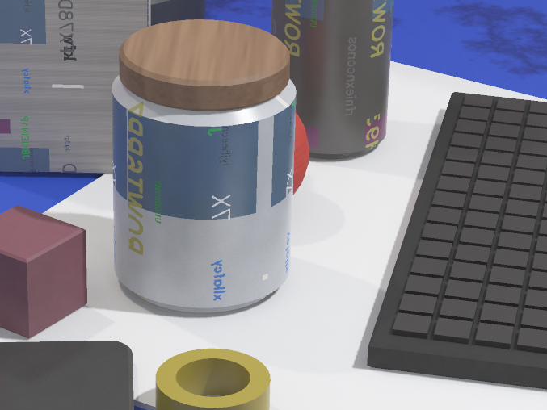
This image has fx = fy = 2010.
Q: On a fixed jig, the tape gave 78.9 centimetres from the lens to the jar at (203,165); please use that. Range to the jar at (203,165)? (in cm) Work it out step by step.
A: Depth = 78.9 cm (your figure)
Answer: 78.9 cm
